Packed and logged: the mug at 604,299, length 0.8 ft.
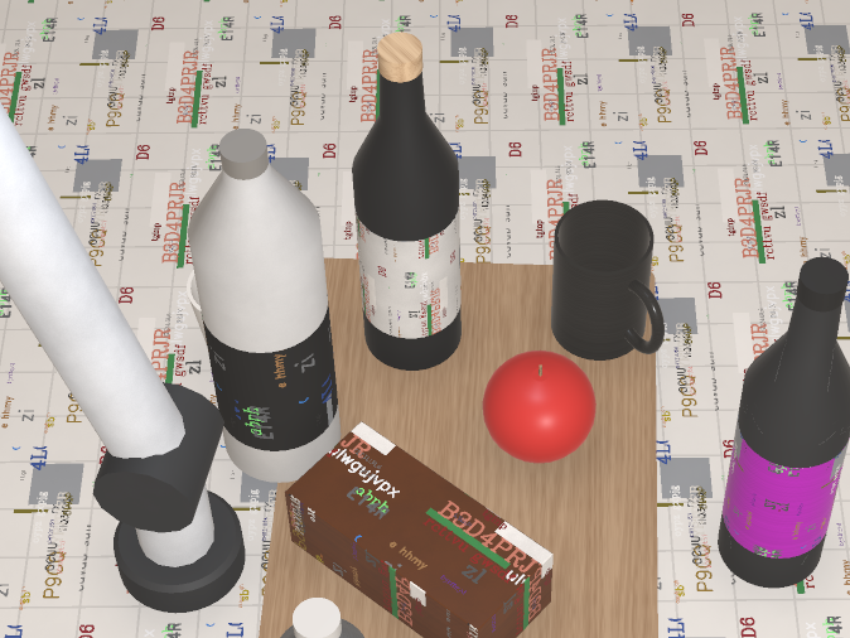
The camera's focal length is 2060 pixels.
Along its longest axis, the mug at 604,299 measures 0.8 ft.
